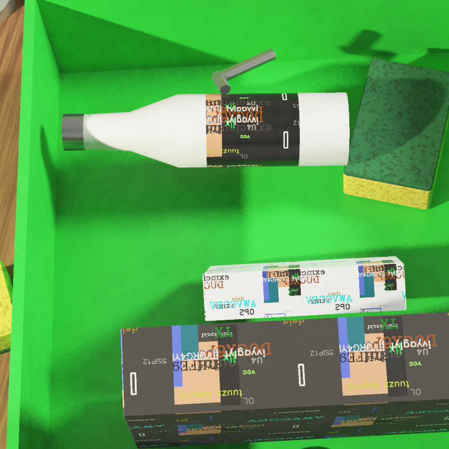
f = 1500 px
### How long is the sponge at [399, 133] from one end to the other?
12.1 cm.

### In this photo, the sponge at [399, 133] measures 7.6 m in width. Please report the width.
It looks closer to 7.6 cm, so I'd double-check that 7.6 m.

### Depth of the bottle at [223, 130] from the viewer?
120.1 cm.

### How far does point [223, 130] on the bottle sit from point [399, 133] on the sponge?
15.5 cm.

